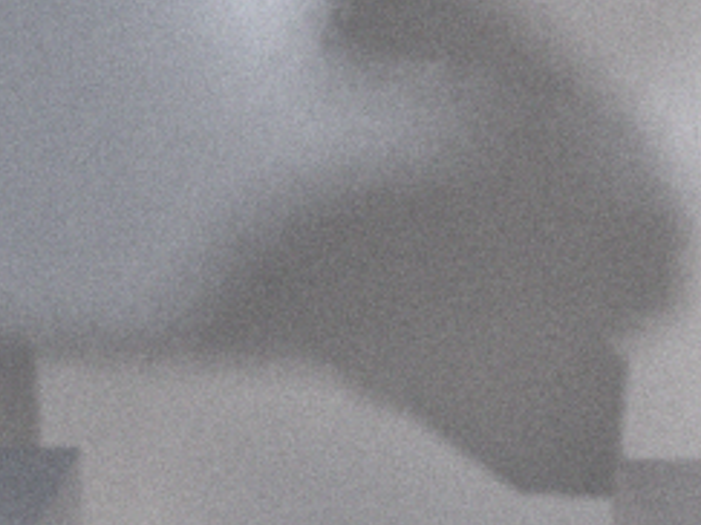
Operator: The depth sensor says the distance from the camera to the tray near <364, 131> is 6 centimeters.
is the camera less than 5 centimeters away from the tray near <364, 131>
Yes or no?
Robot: No
